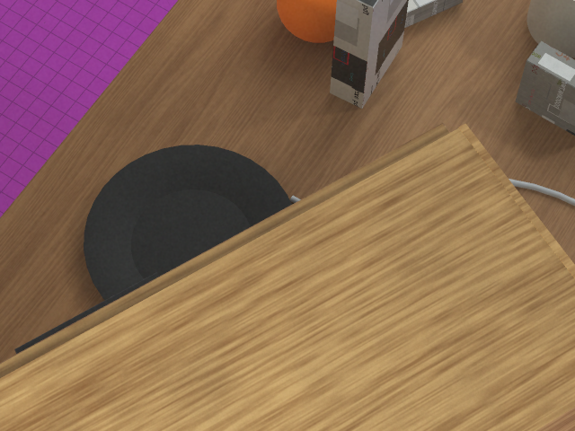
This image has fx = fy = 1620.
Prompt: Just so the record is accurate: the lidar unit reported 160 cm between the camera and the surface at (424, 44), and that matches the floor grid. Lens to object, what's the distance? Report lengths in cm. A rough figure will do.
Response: 160 cm

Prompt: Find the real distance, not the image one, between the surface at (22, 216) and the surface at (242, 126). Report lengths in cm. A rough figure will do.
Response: Roughly 22 cm

